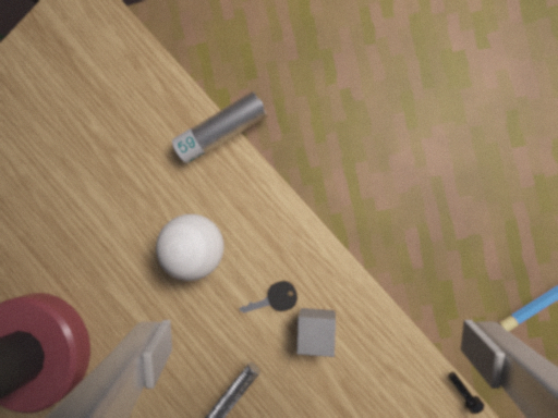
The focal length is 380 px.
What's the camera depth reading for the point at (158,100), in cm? 29.6 cm
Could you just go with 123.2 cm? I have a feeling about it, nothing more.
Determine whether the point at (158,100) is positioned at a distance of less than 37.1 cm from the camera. yes
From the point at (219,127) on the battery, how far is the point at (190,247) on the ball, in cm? 8.8 cm
